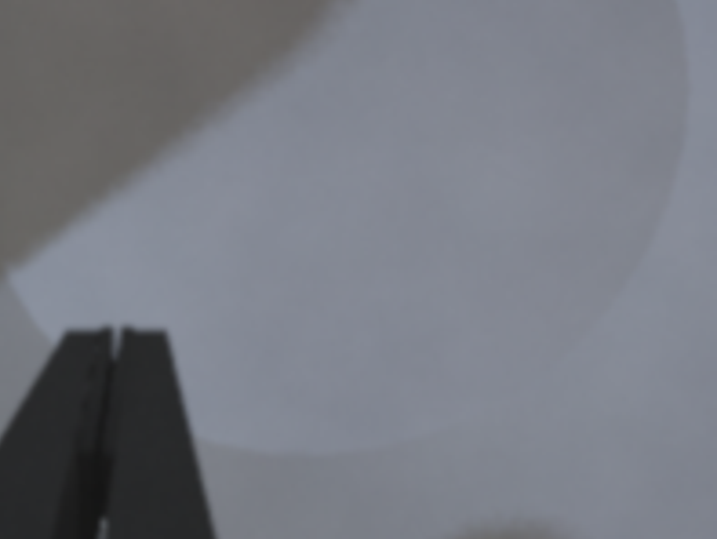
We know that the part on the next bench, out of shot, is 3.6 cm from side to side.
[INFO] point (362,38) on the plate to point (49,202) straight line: 6.9 cm.
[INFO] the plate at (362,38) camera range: 16.5 cm.
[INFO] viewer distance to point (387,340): 19.5 cm.
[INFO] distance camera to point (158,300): 17.9 cm.
